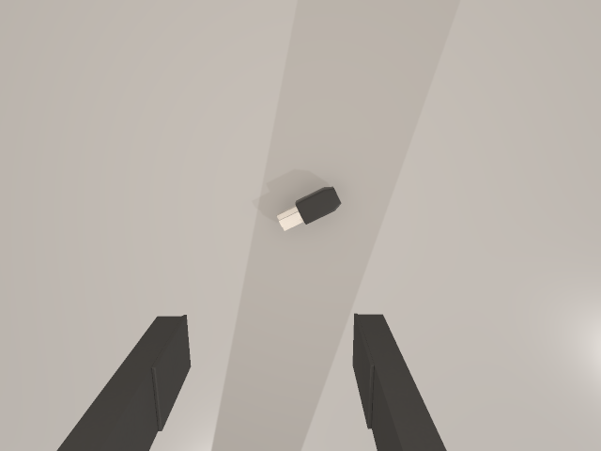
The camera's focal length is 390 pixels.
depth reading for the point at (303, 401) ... 30.6 centimetres
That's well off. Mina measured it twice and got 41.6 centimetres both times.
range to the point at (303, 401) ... 41.6 centimetres
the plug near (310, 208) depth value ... 34.5 centimetres
